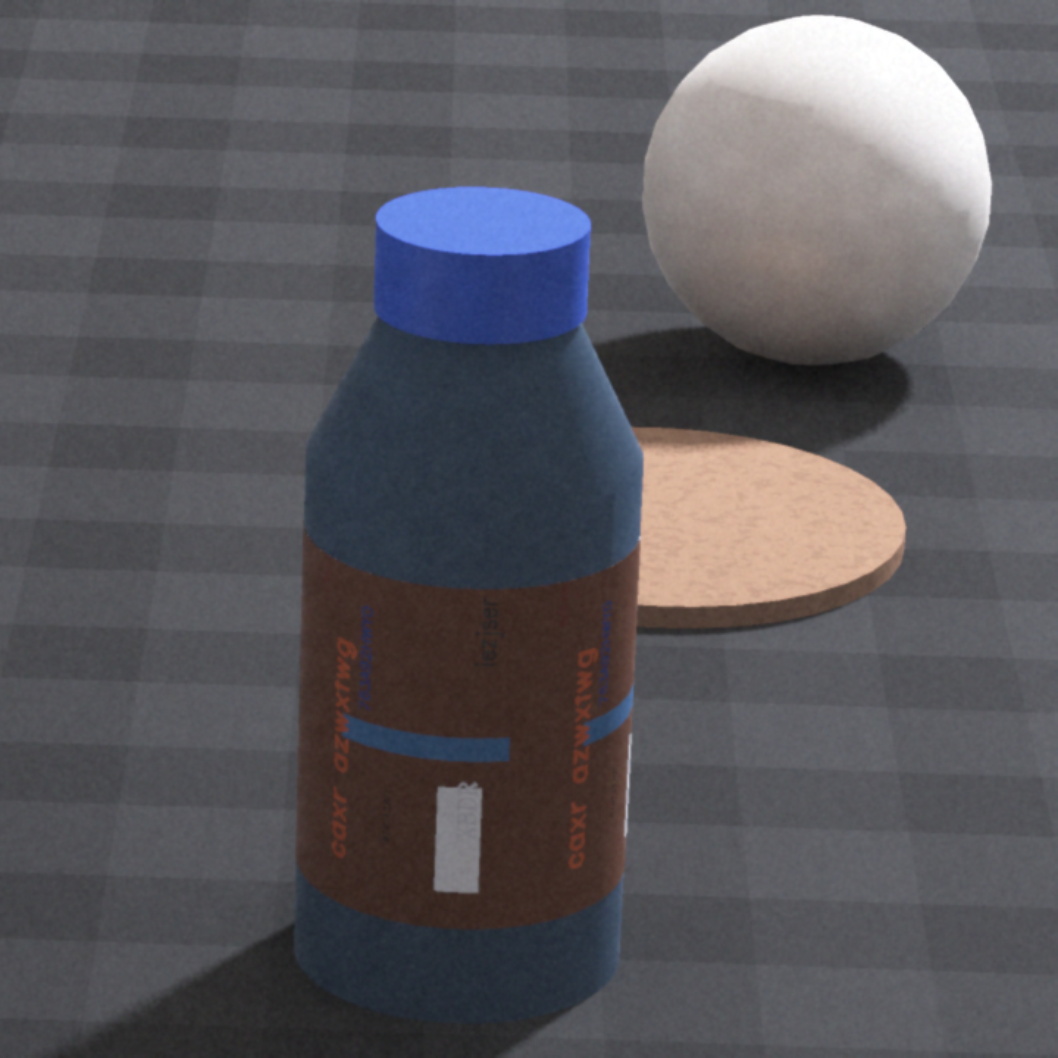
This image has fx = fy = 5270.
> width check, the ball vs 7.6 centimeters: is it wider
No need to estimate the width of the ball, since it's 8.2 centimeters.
yep
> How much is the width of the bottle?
6 centimeters
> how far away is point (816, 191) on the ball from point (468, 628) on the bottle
33.8 centimeters
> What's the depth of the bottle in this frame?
92.5 centimeters
